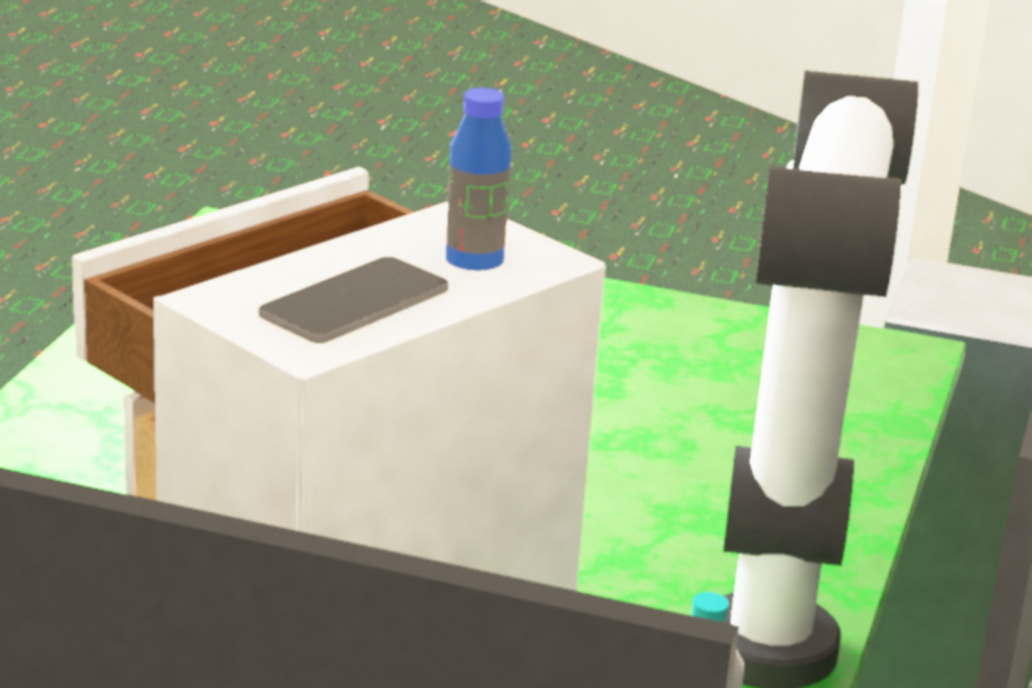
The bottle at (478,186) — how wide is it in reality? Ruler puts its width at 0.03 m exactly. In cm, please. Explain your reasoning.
Actual size = 3.0 cm (given)
So the width is 3.0 cm.
